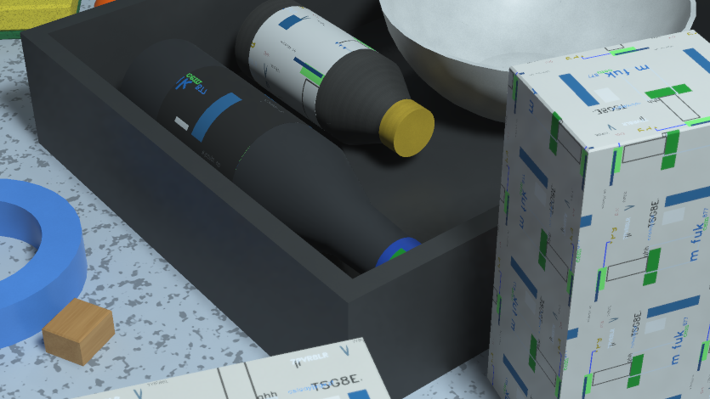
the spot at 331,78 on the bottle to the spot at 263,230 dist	7 inches
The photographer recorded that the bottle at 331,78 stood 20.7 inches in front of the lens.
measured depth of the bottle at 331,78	20.7 inches
